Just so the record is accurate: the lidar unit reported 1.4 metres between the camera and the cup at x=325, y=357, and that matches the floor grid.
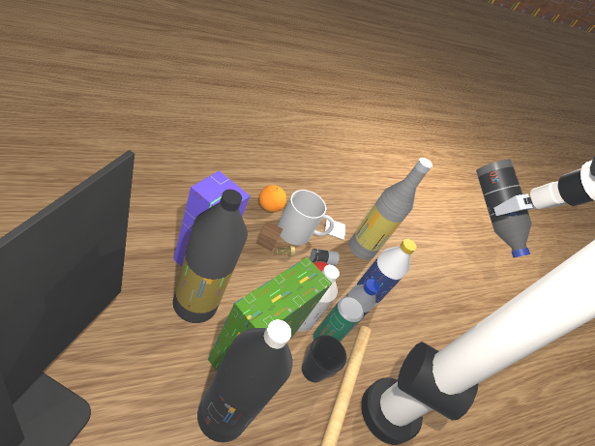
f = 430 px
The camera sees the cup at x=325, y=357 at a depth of 1.4 metres.
